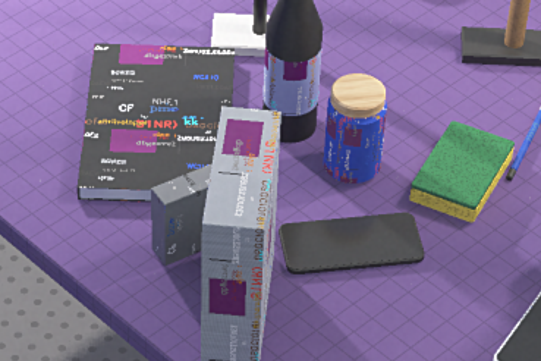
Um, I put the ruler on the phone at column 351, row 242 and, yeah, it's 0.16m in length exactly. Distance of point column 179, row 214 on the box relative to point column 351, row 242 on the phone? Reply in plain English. A straight line from point column 351, row 242 on the phone to point column 179, row 214 on the box would be 0.21m long.
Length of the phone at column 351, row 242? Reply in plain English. The true length of the phone at column 351, row 242, not its pixel size, is 0.16m.
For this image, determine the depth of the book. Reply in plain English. Along the camera's viewing axis, the book is 2.39m out.
